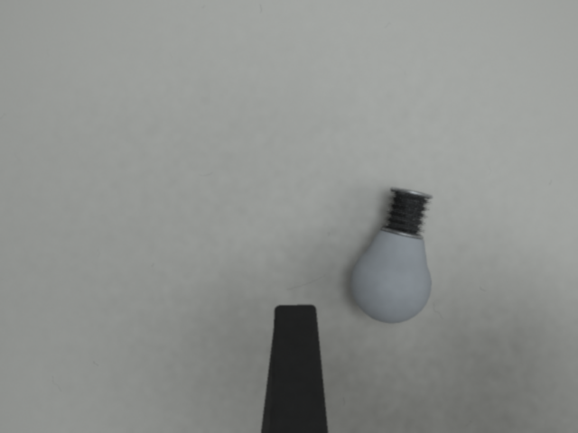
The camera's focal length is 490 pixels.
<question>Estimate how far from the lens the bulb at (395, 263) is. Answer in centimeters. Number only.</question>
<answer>17.7</answer>
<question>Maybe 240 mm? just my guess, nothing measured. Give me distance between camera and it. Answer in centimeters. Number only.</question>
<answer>17.7</answer>
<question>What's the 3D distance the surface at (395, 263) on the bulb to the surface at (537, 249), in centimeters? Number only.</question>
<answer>6.7</answer>
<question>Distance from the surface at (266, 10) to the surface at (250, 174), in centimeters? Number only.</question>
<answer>6.8</answer>
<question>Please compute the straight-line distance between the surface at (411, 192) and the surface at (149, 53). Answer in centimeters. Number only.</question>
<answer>12.3</answer>
